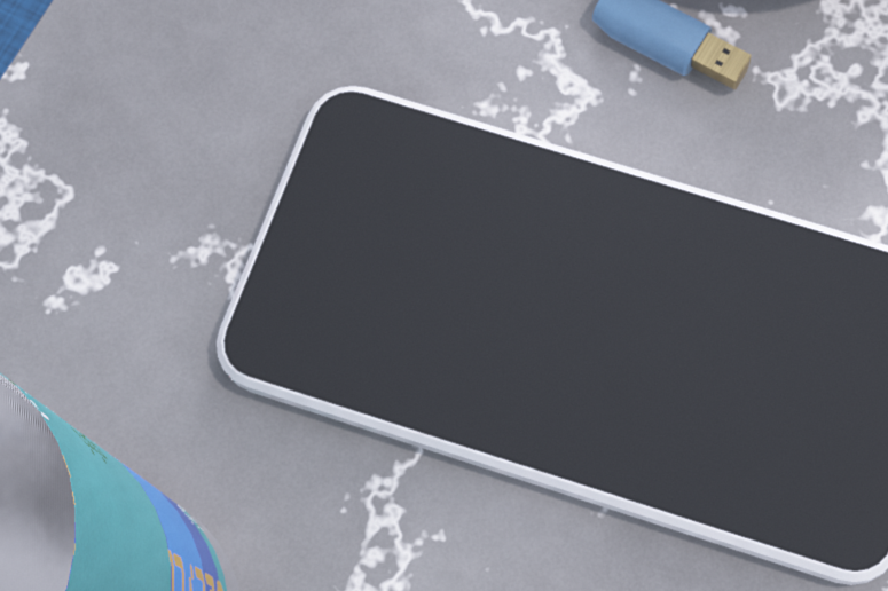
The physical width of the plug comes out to 0.013 meters.
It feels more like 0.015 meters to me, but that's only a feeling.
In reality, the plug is 0.013 meters wide.
